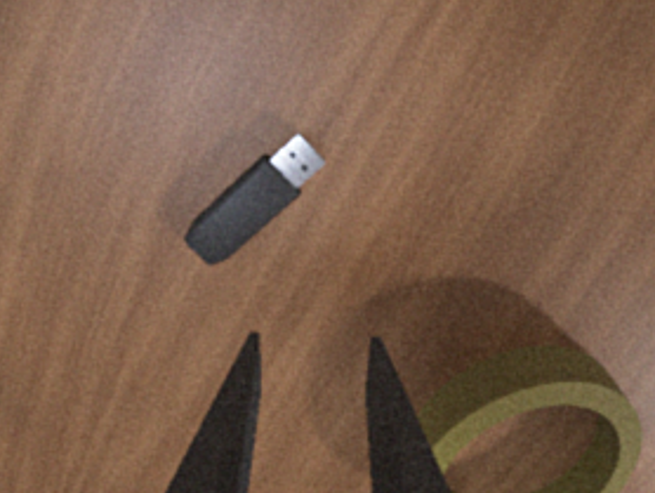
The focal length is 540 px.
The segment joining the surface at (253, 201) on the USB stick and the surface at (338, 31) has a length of 5.7cm.
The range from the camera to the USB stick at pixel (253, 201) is 16.3cm.
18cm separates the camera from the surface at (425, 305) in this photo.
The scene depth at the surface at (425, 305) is 18cm.
